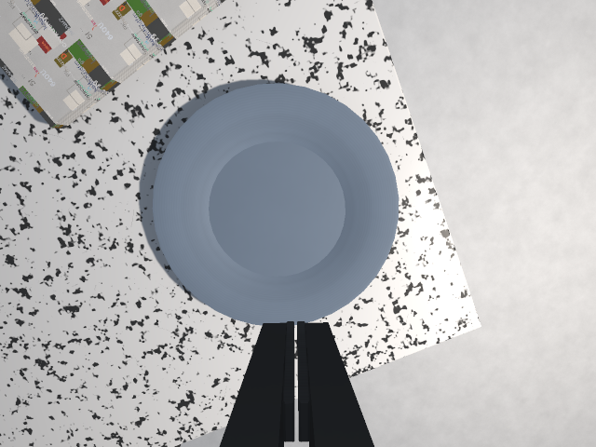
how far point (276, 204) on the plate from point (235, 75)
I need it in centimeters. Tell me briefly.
Straight line: 12.3 cm.
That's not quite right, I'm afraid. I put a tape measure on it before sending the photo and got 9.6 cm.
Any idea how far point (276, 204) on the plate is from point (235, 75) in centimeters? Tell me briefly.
Straight line: 9.6 cm.
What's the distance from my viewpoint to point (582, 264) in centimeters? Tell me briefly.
78.4 cm from the camera.
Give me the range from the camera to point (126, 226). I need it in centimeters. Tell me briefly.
26.2 cm.
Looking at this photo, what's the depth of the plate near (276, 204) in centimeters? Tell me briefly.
25.9 cm from the camera.
